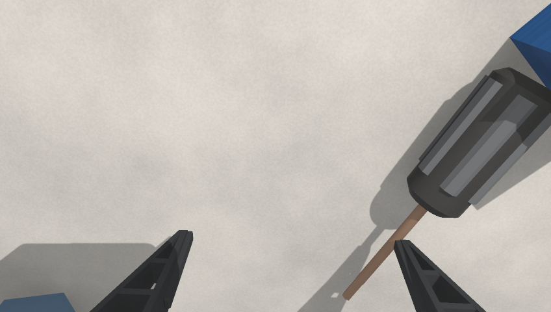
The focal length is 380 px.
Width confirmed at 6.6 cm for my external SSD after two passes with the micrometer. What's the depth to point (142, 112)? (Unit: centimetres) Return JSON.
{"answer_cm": 13}
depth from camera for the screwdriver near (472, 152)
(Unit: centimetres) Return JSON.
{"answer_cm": 11.3}
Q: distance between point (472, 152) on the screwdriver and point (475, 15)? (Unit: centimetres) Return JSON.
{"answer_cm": 4.1}
